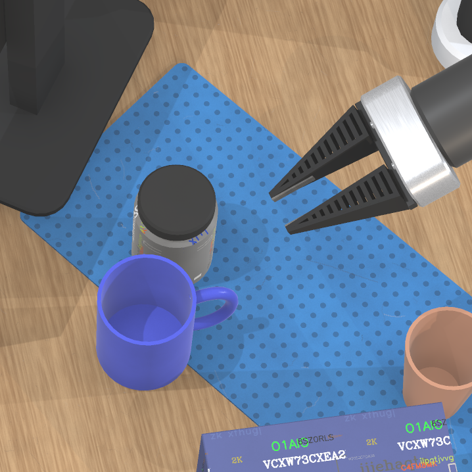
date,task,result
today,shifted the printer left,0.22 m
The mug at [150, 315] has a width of 0.09 m.
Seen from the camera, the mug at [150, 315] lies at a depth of 1.86 m.
